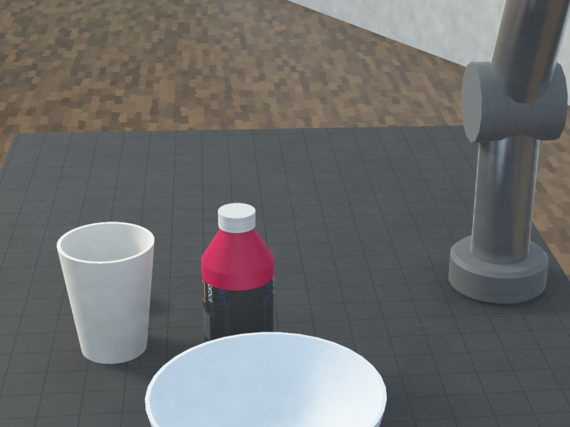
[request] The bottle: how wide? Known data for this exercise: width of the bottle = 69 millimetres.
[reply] The span of the bottle from edge to edge is 69 millimetres.
